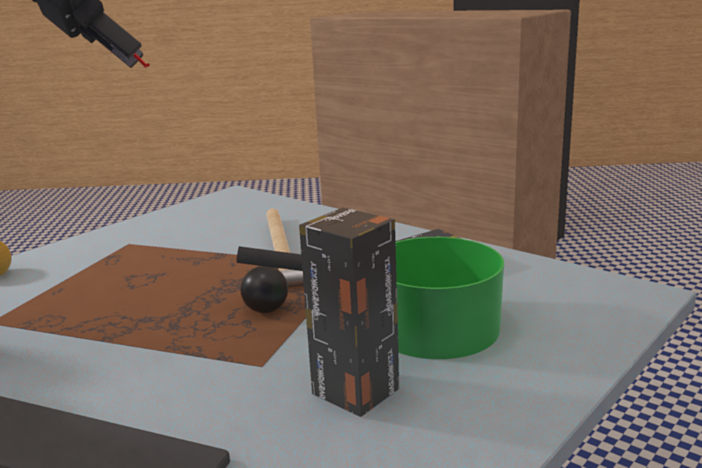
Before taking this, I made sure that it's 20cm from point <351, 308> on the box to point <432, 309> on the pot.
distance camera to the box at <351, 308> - 90cm
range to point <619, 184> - 531cm
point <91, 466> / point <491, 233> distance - 207cm
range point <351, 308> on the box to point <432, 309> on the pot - 20cm
